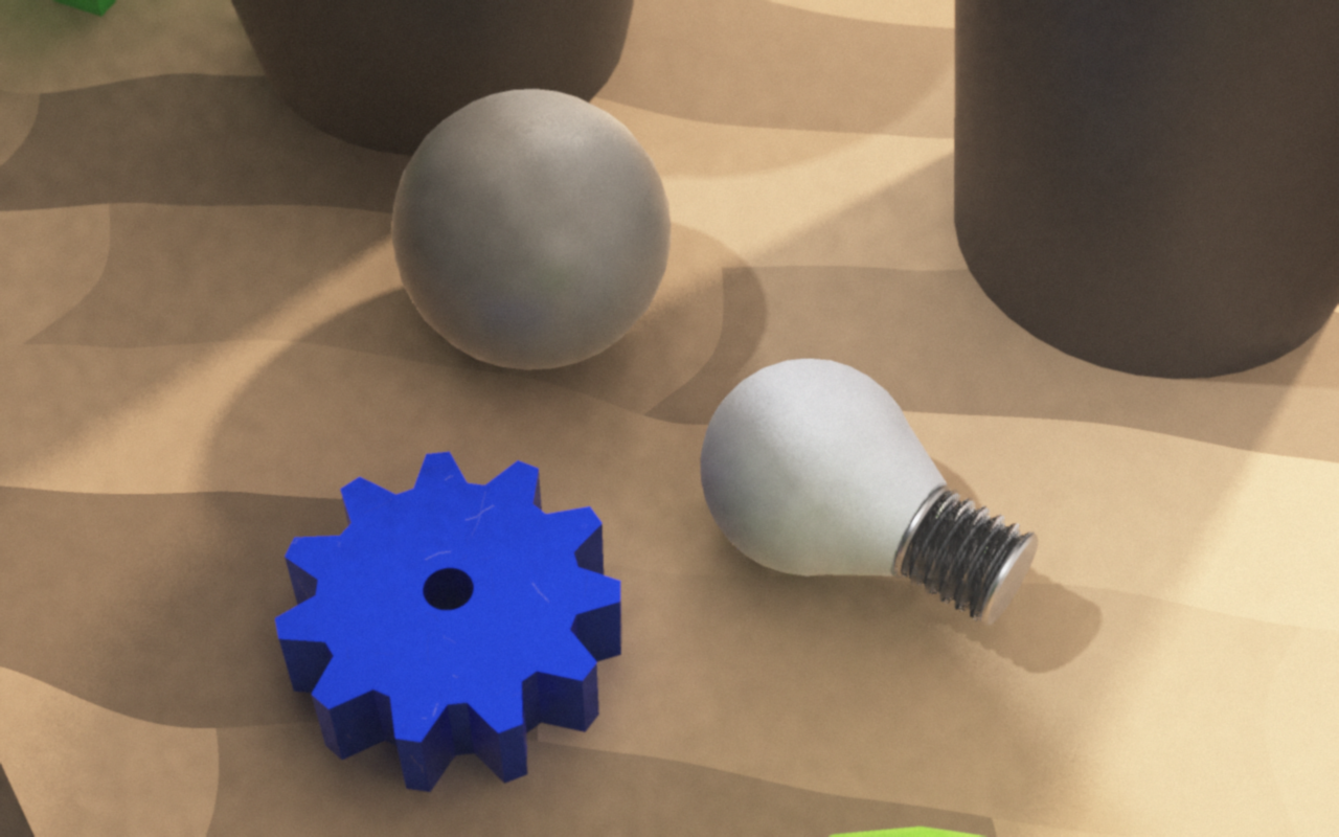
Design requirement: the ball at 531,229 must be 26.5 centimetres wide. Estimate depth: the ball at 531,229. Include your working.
True size ≈ 3.8 cm
Opposite edges: (392, 229), (670, 229)
Size in the image = 670 - 392 = 278 px
Focal length ≈ 1960 px
Depth = focal length × true size / size in the image = 1960 × 3.8 / 278 = 26.8 cm
